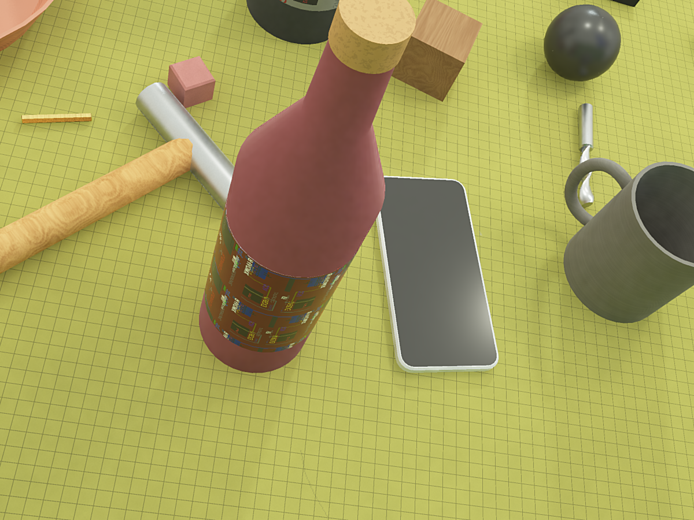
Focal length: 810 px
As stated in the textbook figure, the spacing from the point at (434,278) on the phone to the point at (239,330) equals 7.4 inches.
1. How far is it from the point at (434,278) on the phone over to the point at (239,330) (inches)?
7.4 inches
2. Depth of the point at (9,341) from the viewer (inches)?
21.6 inches
